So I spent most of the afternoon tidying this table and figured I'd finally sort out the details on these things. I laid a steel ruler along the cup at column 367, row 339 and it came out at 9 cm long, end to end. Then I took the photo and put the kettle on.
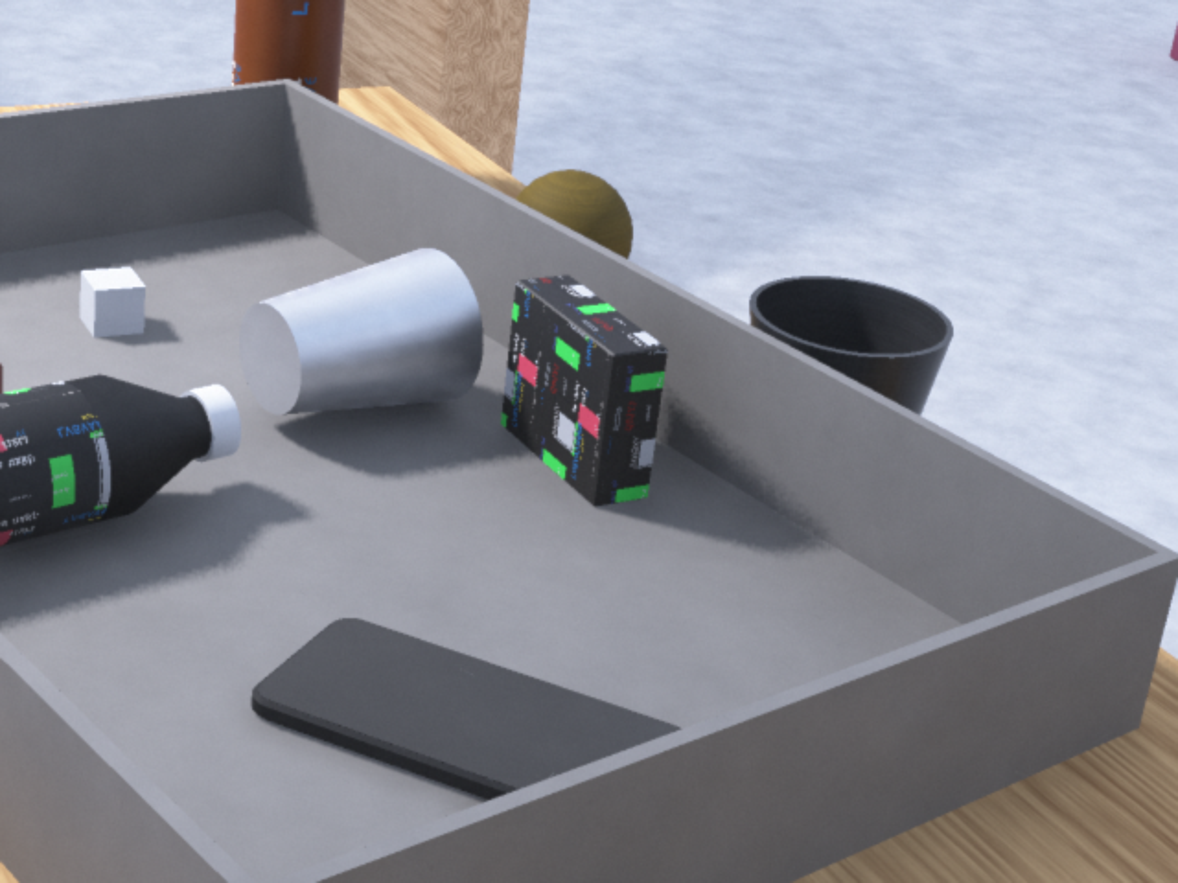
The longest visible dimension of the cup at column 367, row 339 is 9 cm.
